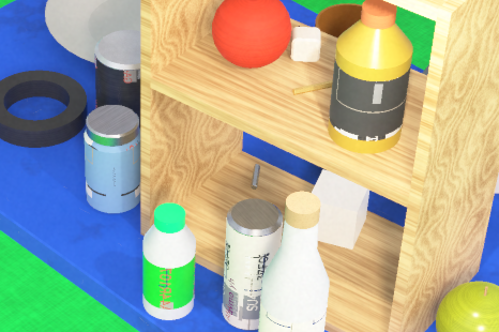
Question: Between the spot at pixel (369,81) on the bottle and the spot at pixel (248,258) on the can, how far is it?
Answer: about 0.21 m

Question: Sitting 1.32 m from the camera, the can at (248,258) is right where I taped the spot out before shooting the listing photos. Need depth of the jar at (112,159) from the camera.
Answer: about 1.45 m

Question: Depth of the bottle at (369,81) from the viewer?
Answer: about 1.22 m

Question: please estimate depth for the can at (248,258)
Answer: 1.32 m

